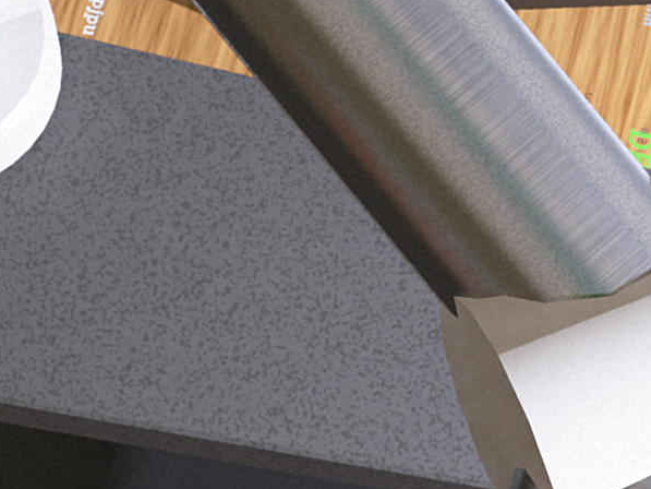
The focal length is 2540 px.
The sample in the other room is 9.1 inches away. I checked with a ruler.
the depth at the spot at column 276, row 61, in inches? 27.1 inches
